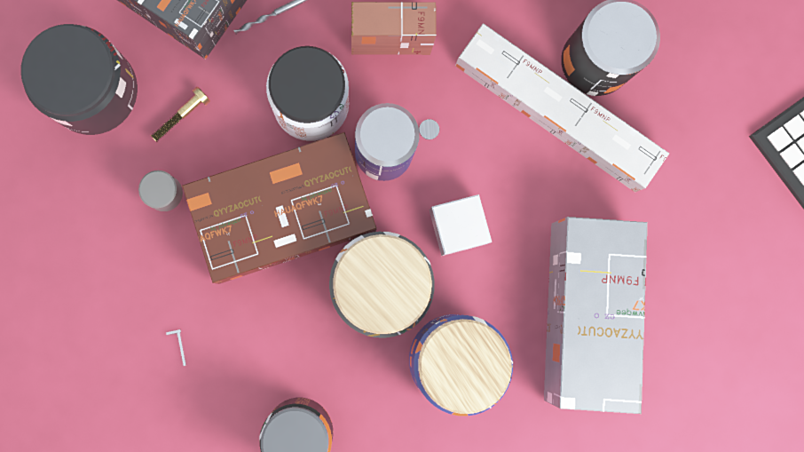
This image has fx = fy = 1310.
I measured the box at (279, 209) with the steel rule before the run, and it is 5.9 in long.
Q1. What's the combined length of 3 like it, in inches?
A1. 17.7

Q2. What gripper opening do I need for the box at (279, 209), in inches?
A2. 3.6

